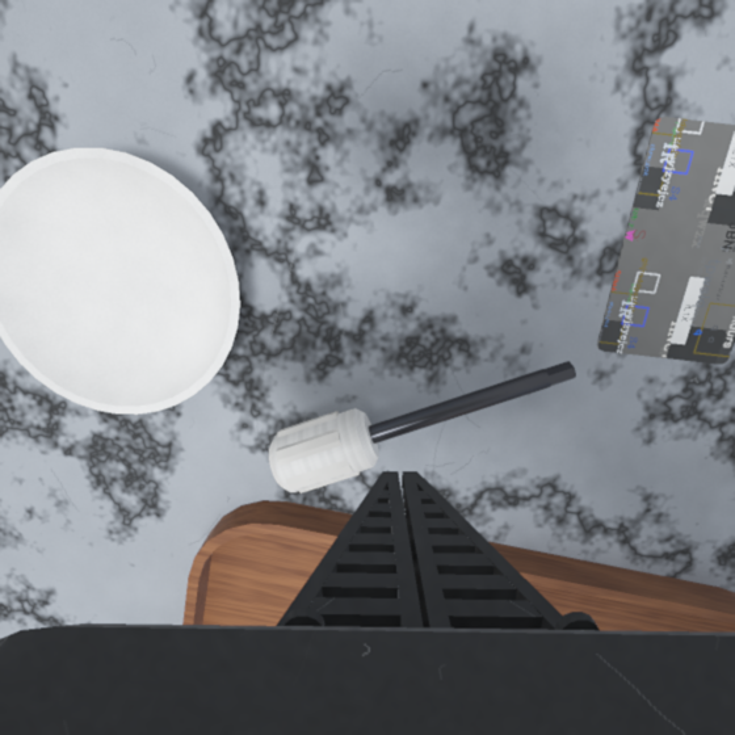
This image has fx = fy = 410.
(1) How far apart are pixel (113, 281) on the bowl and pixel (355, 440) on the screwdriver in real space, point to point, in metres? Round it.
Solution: 0.11 metres
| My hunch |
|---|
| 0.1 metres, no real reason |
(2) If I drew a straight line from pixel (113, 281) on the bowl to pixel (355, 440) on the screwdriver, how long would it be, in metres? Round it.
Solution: 0.11 metres
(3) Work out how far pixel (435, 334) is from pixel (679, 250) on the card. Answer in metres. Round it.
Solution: 0.1 metres
